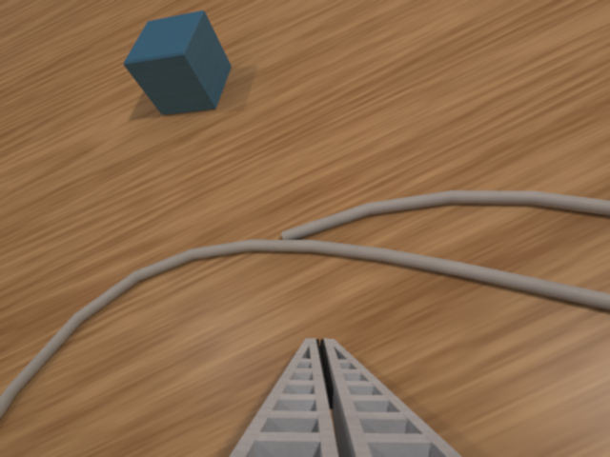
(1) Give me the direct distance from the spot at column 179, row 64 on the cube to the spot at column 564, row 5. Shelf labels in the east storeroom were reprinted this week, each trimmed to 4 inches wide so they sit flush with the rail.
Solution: 9.5 inches.
